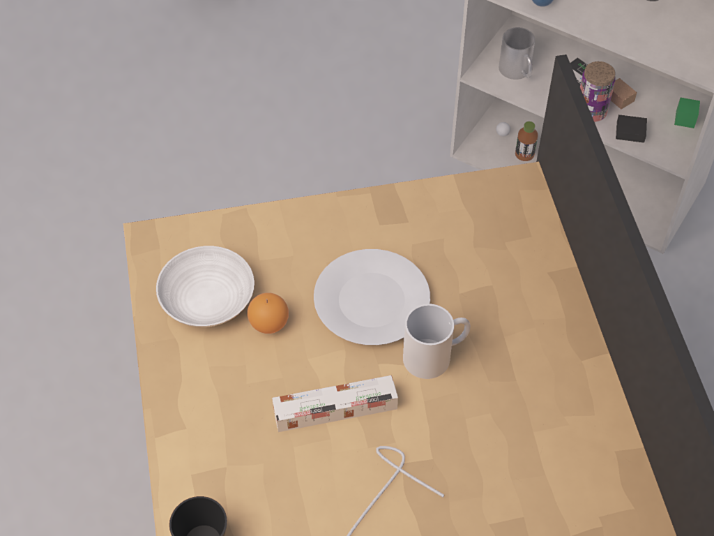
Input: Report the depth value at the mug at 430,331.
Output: 2.12 m.
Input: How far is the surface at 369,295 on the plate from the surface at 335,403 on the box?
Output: 0.25 m.
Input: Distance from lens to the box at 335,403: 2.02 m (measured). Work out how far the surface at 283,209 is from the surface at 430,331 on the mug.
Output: 0.39 m.
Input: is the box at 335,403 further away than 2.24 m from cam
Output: No.
